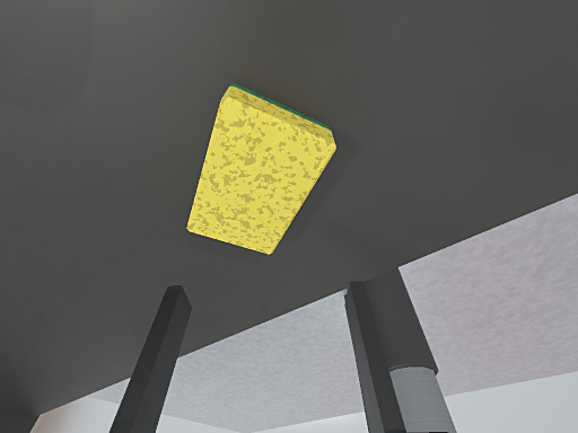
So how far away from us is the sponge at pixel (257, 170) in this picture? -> 157 millimetres
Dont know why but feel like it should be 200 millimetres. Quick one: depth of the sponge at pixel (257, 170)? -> 157 millimetres
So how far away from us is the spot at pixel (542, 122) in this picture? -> 166 millimetres
